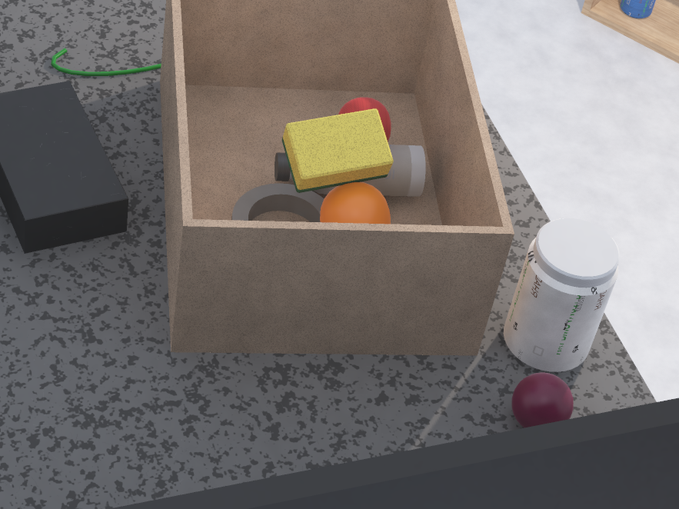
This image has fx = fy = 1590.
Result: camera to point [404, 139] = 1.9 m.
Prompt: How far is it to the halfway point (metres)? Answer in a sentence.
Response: That comes to 0.95 m.

